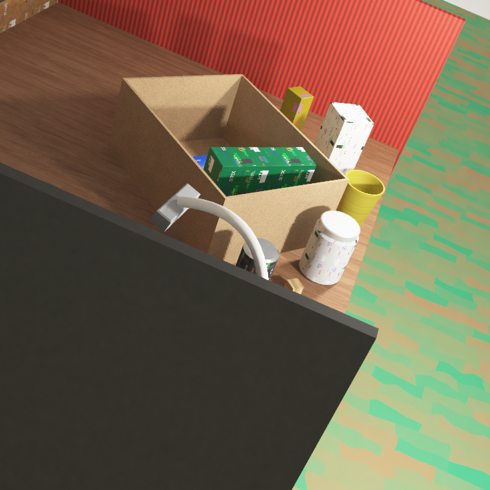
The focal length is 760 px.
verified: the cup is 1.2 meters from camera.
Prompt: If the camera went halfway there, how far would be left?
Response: 0.6 meters

